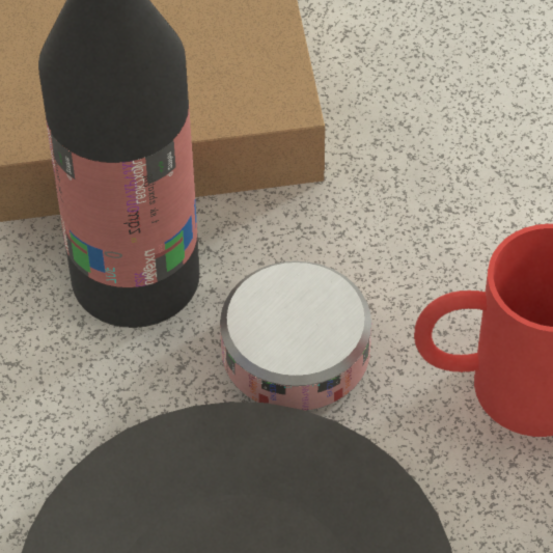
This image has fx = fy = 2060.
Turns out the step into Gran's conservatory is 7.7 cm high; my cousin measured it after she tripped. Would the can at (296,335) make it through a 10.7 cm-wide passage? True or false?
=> True.
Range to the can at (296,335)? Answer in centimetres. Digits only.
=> 114.6
